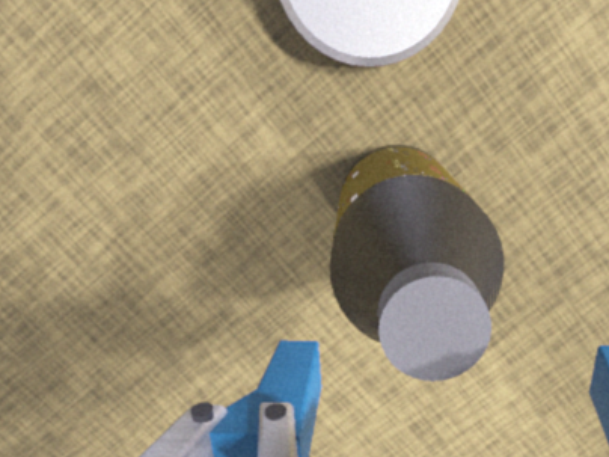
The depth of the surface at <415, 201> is 20 cm.
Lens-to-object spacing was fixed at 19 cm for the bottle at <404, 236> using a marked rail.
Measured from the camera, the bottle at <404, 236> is 19 cm away.
